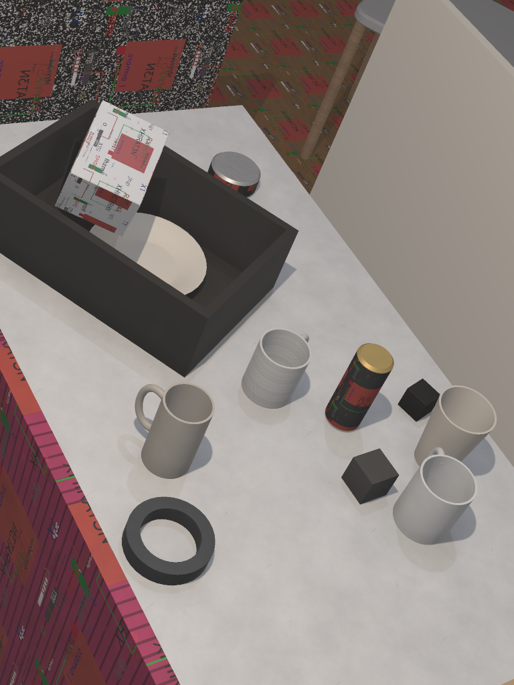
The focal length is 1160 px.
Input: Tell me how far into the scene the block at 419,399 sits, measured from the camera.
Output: 1.66 m.
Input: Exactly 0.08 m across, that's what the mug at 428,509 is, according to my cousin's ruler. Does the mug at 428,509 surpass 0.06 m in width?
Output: Yep.
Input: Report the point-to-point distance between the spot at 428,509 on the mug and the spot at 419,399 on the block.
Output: 0.23 m.
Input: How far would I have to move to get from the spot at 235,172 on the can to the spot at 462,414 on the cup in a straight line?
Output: 0.58 m.
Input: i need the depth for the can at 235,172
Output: 1.94 m.
